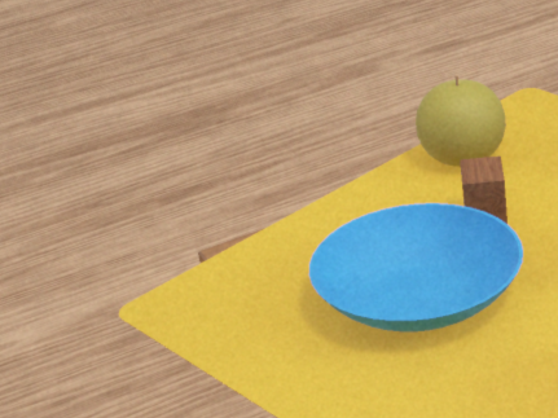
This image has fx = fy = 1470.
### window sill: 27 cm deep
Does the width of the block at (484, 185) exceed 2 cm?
Yes.

